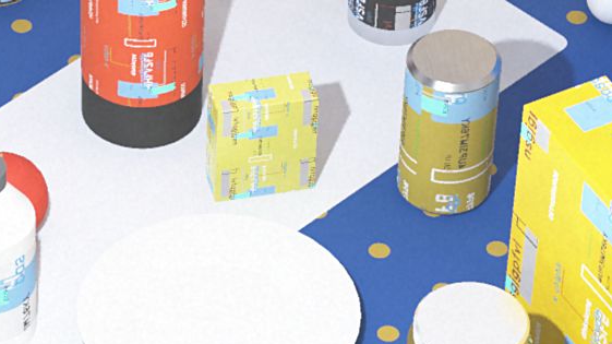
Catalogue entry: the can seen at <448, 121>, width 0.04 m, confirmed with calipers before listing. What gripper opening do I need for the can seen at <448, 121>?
0.04 m
